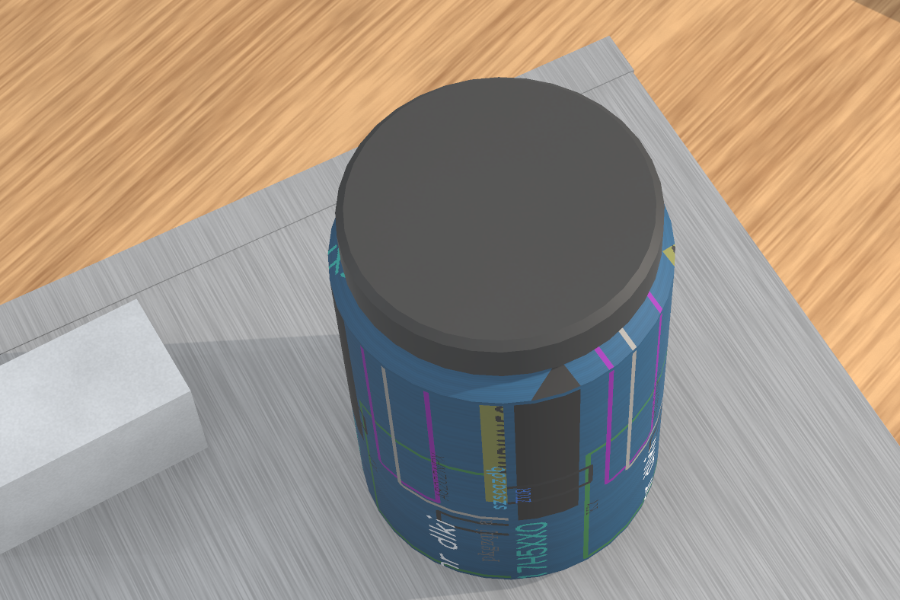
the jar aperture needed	8.2cm
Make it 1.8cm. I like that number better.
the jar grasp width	8.2cm
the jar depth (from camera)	48.2cm
